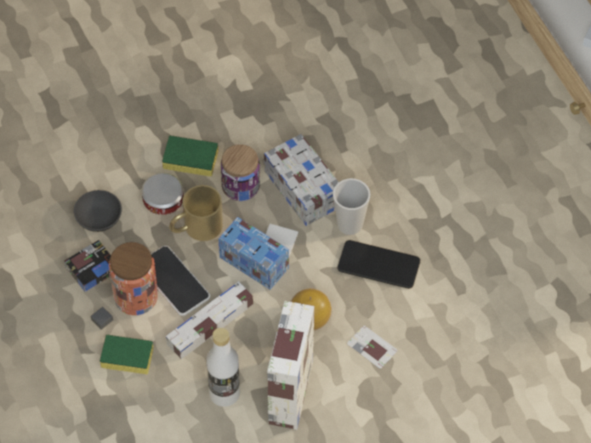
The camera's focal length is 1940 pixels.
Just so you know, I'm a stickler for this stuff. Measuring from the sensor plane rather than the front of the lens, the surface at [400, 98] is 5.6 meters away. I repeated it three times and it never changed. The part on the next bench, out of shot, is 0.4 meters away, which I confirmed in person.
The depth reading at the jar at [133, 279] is 5.06 meters.
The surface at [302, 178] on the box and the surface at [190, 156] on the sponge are 0.34 meters apart.
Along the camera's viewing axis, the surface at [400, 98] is 5.6 meters out.
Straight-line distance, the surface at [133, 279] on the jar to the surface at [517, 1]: 1.4 meters.
